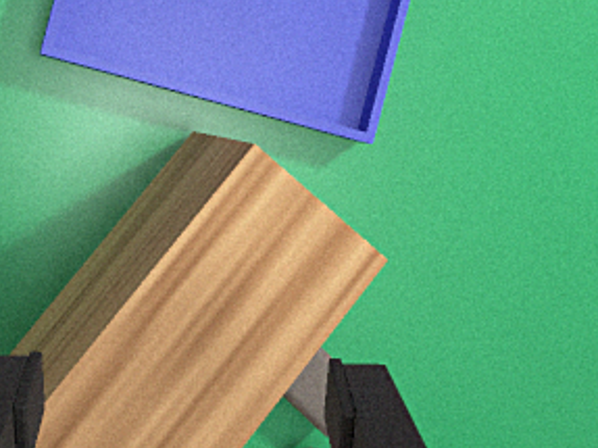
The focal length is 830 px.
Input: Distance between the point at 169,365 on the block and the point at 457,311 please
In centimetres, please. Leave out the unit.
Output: 12.3
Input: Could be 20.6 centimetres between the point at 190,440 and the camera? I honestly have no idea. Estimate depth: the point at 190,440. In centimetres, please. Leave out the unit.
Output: 19.1
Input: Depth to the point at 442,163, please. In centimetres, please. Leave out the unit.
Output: 27.2
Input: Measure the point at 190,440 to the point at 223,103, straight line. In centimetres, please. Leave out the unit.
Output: 9.3
